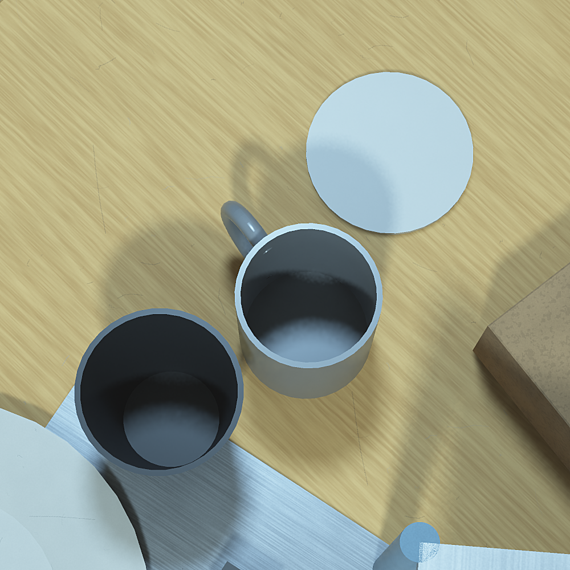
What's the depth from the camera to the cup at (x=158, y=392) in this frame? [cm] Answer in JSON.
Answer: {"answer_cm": 101.4}
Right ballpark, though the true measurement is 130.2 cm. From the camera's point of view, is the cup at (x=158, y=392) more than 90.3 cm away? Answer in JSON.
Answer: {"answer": true}
